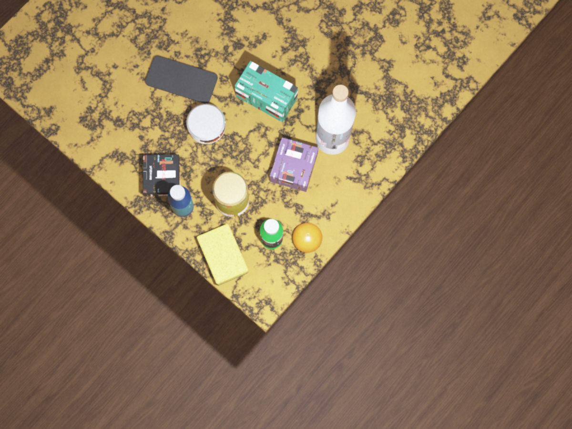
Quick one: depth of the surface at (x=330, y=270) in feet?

9.5

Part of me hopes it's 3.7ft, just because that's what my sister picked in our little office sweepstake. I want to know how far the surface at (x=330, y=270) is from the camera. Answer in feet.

9.5

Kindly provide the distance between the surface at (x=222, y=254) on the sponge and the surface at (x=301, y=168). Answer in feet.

0.8

